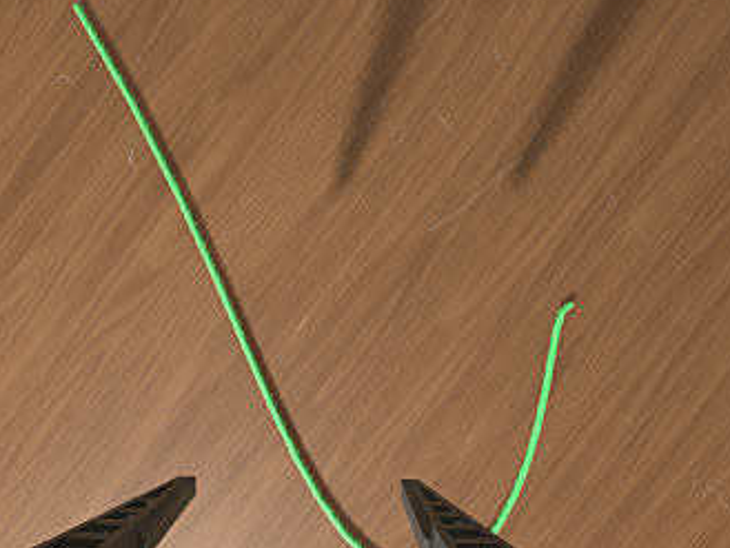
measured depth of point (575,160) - 20.2 cm.
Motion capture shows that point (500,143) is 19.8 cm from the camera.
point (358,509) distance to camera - 17.7 cm.
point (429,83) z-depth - 19.6 cm.
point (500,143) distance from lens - 19.8 cm.
